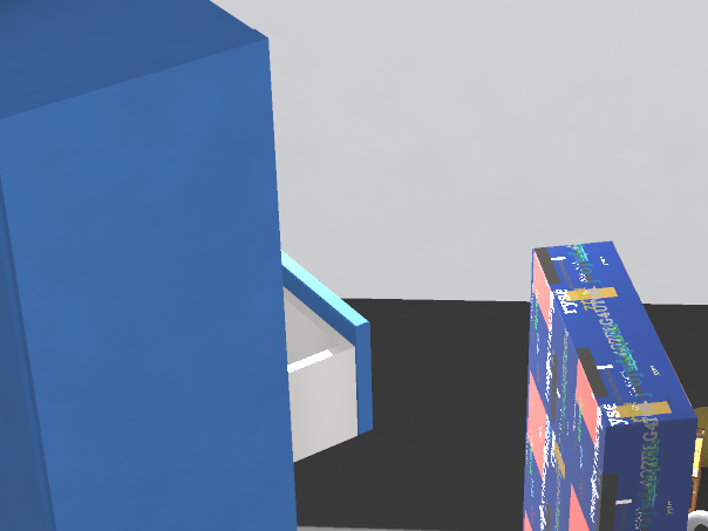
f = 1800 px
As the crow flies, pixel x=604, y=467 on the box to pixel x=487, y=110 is 25 in.
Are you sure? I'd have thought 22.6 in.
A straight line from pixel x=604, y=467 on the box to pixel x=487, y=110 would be 25 in long.
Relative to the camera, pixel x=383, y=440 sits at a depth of 60.3 in.
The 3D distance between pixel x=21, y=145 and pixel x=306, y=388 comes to 13.1 in.
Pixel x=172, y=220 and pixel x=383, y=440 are 18.9 in apart.
